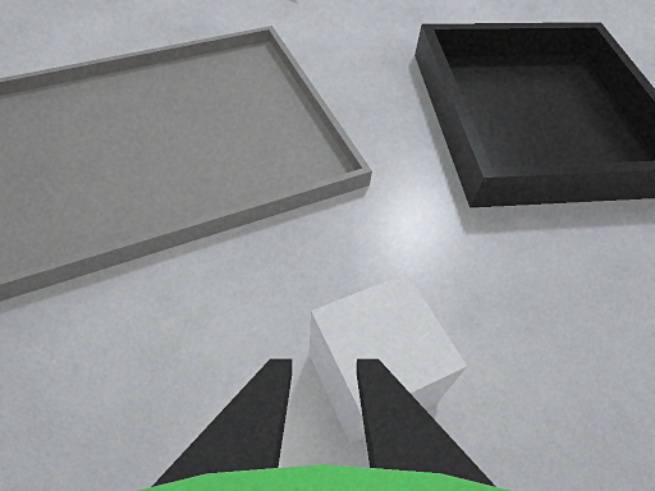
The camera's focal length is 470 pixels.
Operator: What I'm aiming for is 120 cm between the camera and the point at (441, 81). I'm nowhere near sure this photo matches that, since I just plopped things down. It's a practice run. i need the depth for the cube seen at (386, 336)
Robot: 17.5 cm
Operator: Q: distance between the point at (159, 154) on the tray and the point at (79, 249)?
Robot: 7.5 cm
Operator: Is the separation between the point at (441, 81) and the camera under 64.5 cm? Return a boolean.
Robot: true
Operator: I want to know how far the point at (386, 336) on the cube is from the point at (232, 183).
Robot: 14.1 cm
